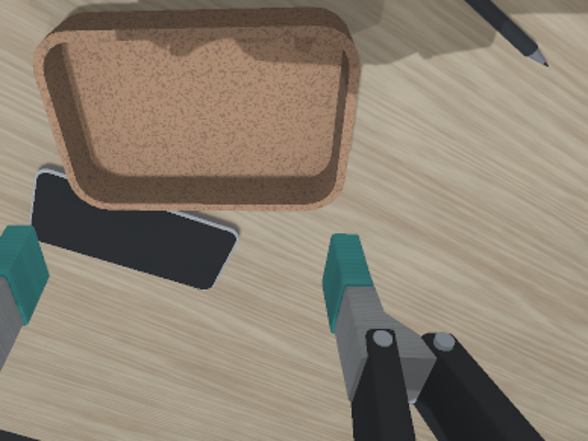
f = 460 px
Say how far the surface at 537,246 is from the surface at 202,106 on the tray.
267 millimetres
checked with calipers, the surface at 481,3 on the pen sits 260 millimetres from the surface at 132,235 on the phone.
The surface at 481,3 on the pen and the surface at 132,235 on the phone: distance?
I get 260 millimetres.
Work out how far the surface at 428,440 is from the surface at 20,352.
461 millimetres
